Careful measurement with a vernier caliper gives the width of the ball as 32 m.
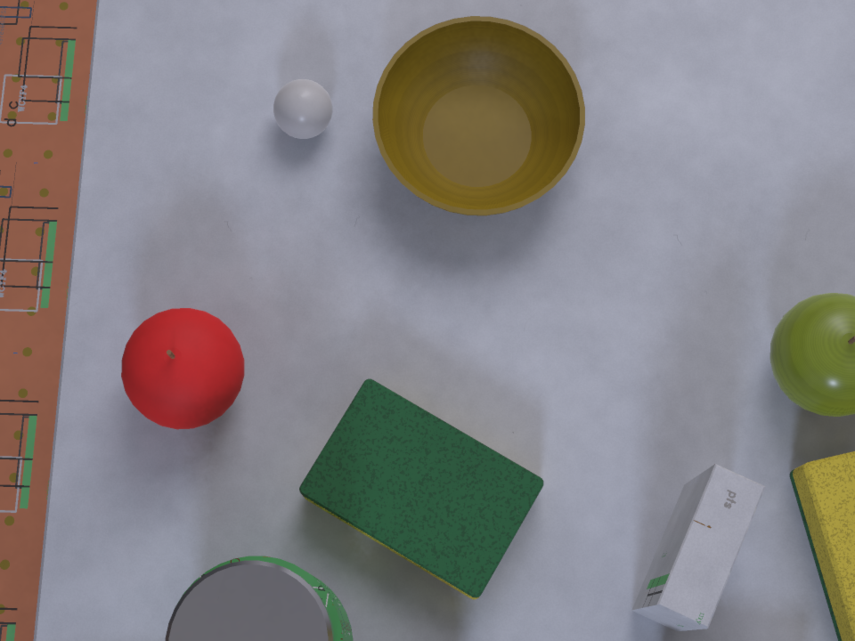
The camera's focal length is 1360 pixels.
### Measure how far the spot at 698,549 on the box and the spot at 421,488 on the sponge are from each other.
About 149 millimeters.

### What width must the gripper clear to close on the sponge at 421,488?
About 72 millimeters.

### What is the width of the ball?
32 m can't be right. It looks like about 32 millimeters.

